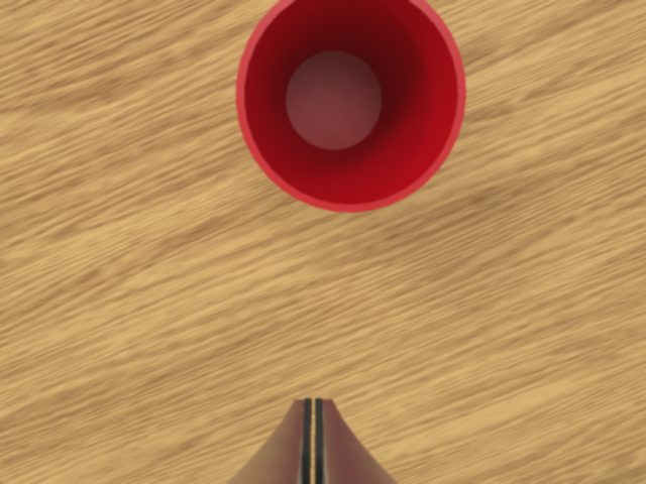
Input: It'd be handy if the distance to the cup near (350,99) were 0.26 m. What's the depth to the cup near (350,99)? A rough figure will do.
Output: It's 0.3 m away.
